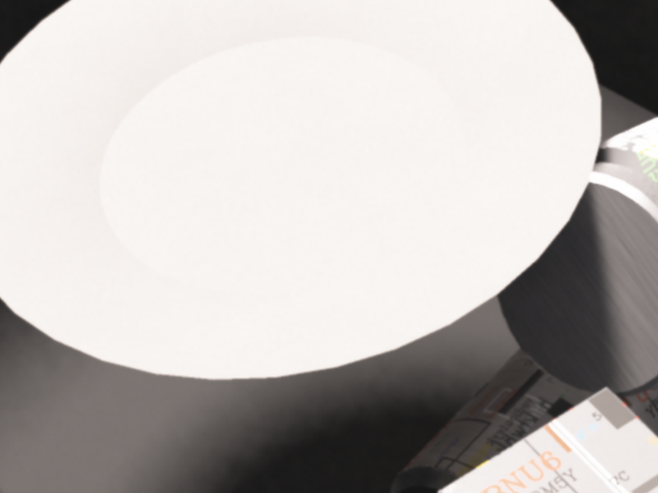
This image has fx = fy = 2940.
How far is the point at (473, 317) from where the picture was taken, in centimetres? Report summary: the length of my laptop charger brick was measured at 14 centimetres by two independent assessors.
102.5 centimetres
